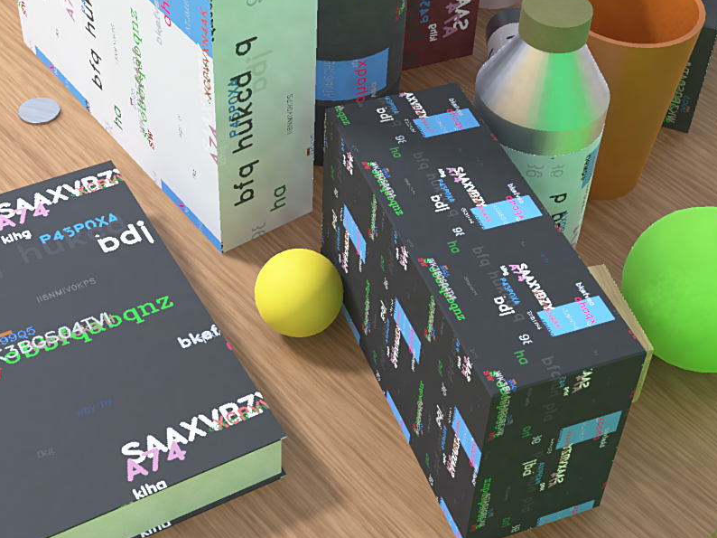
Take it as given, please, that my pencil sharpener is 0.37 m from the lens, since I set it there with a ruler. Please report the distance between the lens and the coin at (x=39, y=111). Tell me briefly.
Roughly 0.678 m.
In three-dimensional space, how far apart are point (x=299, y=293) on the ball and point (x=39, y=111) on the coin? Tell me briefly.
My estimate is 0.216 m.
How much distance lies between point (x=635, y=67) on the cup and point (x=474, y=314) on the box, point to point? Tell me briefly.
Roughly 0.185 m.
